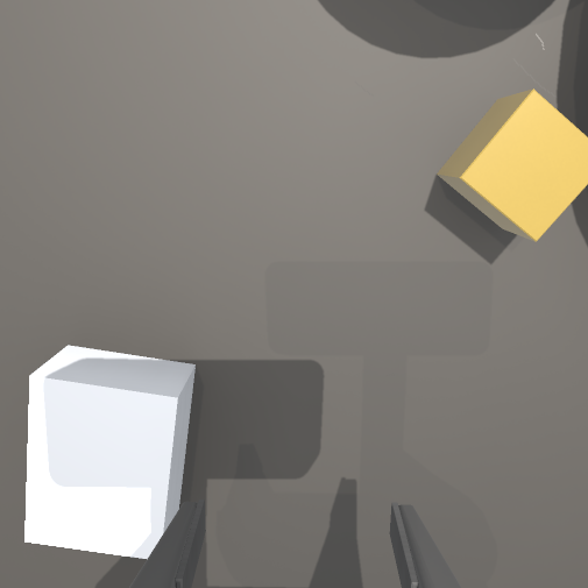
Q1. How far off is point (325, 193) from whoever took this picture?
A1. 181 mm

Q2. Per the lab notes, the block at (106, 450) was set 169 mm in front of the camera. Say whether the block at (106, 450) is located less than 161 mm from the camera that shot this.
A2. no

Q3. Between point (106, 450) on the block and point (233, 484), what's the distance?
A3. 53 mm

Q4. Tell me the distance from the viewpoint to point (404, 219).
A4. 176 mm

